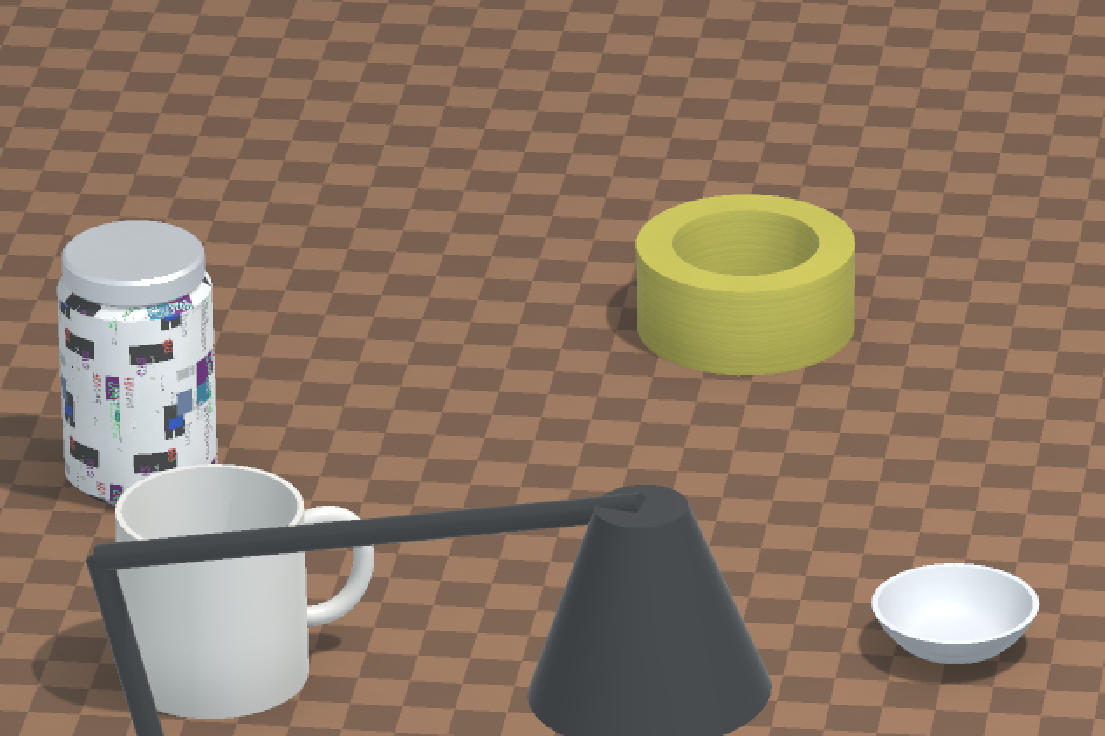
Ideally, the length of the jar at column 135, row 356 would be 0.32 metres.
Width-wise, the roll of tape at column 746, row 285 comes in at 0.11 metres.
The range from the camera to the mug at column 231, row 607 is 4.42 metres.
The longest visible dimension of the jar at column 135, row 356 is 0.13 metres.
